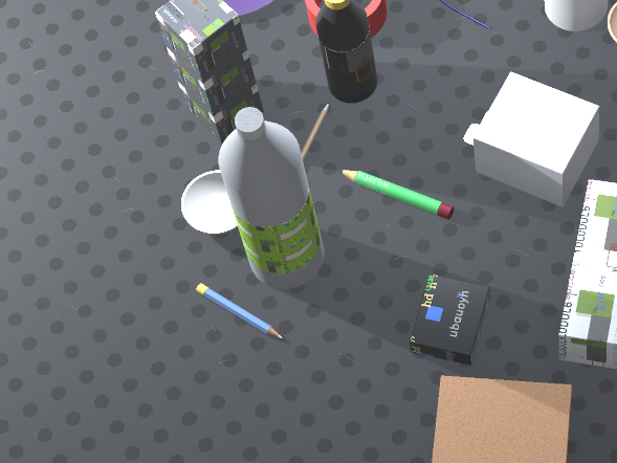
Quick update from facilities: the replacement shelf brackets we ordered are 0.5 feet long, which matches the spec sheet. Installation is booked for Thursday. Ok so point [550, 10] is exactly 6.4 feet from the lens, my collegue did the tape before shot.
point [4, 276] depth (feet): 6.3
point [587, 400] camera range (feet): 5.8
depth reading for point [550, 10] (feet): 6.4
